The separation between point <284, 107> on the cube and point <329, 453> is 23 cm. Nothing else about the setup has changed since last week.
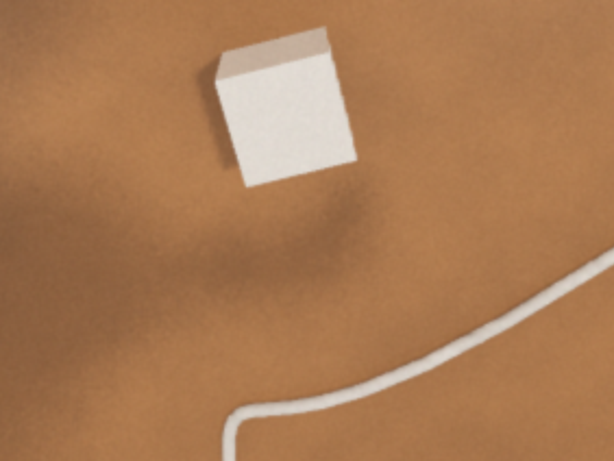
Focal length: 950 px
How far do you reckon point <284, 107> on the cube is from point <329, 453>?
23 cm
